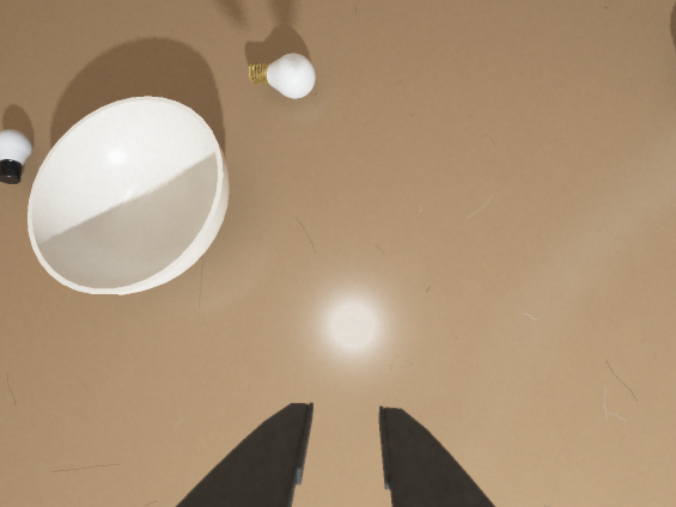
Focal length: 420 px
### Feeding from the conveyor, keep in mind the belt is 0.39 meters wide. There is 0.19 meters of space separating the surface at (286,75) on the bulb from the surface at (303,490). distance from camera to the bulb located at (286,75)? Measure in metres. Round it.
0.21

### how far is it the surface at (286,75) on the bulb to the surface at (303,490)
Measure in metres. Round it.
0.19

